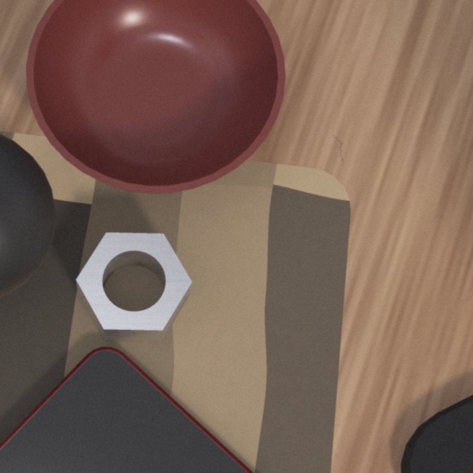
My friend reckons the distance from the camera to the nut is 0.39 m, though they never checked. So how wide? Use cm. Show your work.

Distance from the camera ≈ 50.8 cm
Edges: (77, 286), (190, 288)
Apparent span = √((190 - 77)² + (288 - 286)²) = 113 px
Focal length ≈ 1330 px
True span = distance from the camera × apparent span / focal length = 50.8 × 113 / 1330 = 4.3 cm
